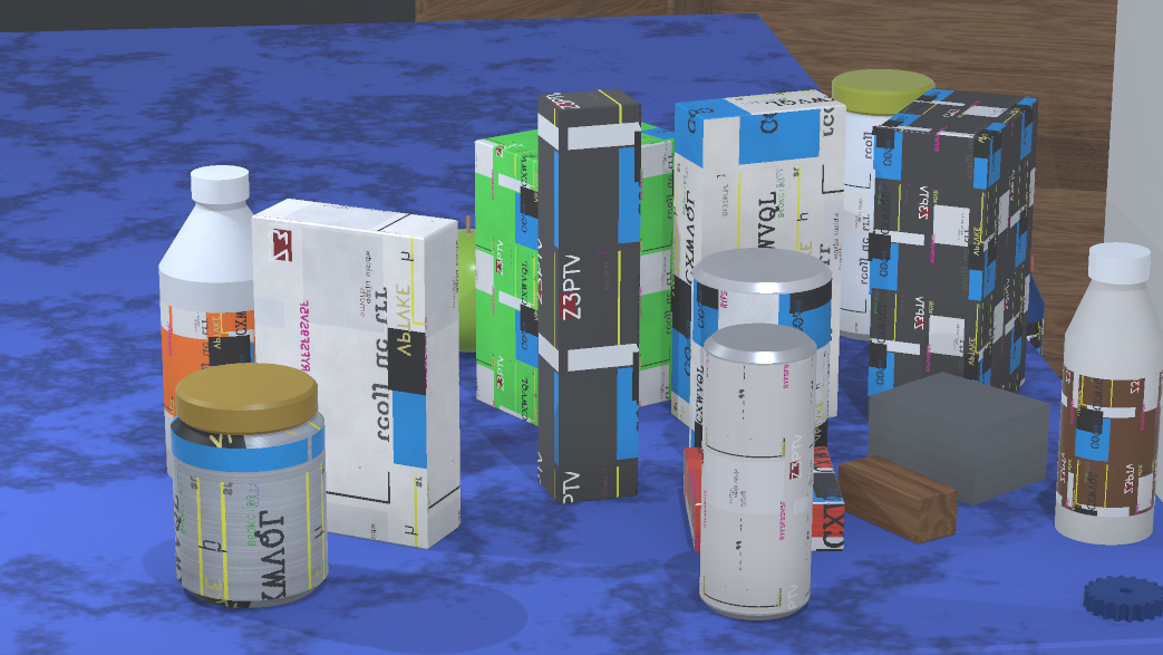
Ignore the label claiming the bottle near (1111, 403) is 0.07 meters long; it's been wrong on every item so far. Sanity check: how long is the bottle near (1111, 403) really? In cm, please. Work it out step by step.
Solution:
Depth ≈ 167.8 cm
Edges: (1102, 544), (1120, 242)
Span in the image = √((1120 - 1102)² + (544 - 242)²) = 303 px
Focal length ≈ 3360 px
True span = depth · span in the image / focal length = 167.8 · 303 / 3360 = 15.1 cm
